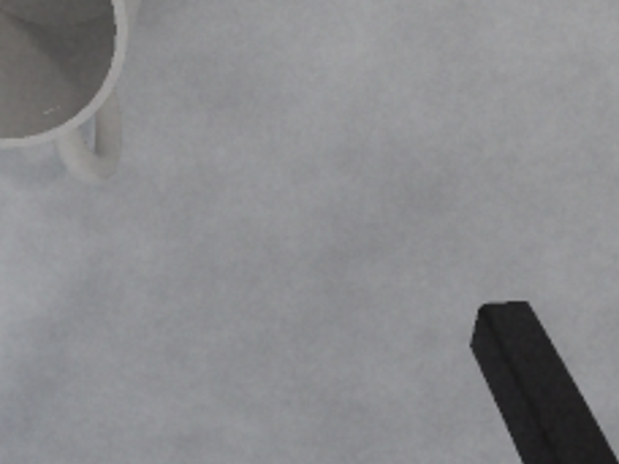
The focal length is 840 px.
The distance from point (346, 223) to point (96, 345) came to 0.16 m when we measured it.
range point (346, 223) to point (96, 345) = 0.16 m
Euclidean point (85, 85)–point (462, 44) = 0.175 m
